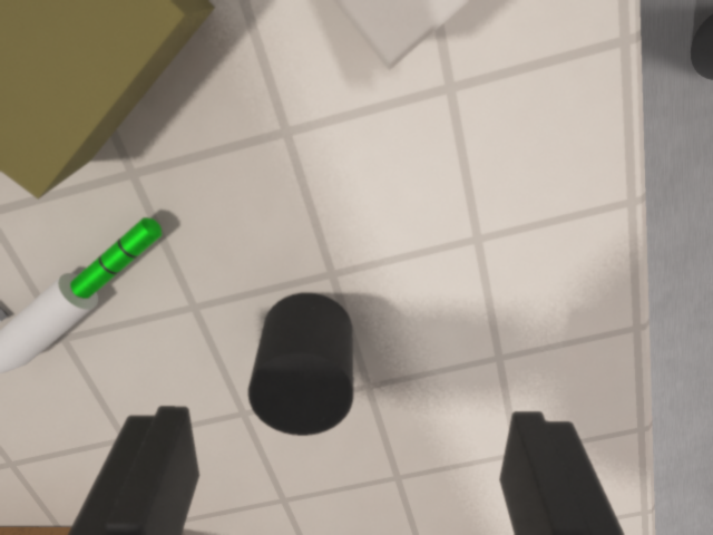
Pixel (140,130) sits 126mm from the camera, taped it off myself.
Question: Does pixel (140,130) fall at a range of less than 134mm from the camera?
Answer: yes

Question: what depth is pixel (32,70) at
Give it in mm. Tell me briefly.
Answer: Relative to the camera, pixel (32,70) sits at a depth of 97mm.

